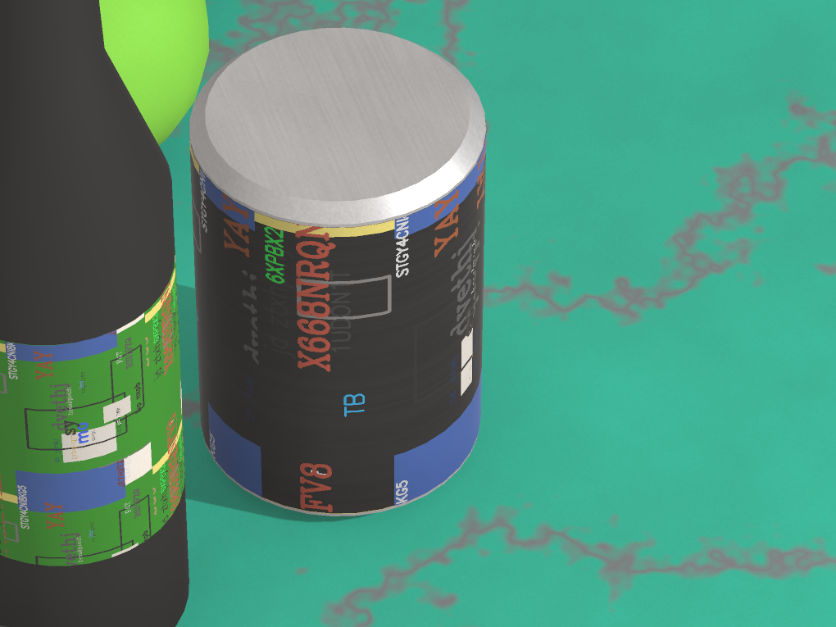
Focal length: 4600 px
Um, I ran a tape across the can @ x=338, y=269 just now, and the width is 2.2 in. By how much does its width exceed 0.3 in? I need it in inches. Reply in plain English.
That comes to 1.9 in.
